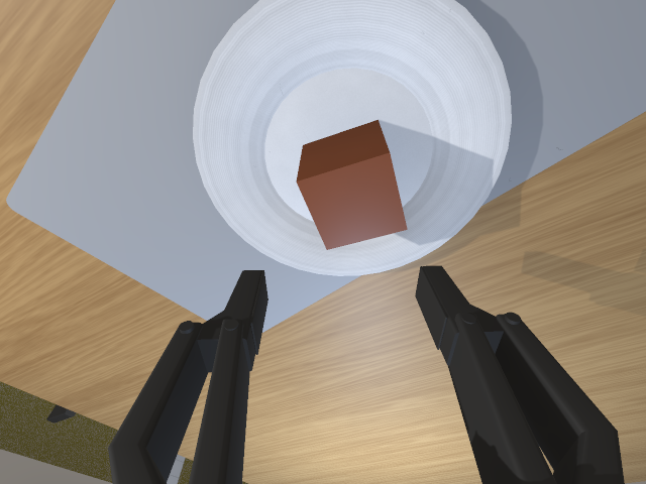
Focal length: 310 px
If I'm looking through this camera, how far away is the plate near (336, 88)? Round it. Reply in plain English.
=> The depth is 18 centimeters.
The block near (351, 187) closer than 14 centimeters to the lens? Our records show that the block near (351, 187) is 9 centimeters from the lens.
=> Yes
